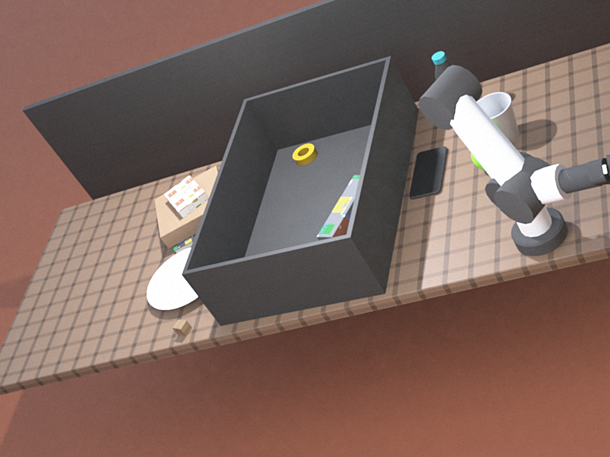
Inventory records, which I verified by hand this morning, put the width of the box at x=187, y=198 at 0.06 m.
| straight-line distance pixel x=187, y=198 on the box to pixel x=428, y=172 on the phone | 0.46 m. |
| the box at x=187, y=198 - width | 0.06 m. |
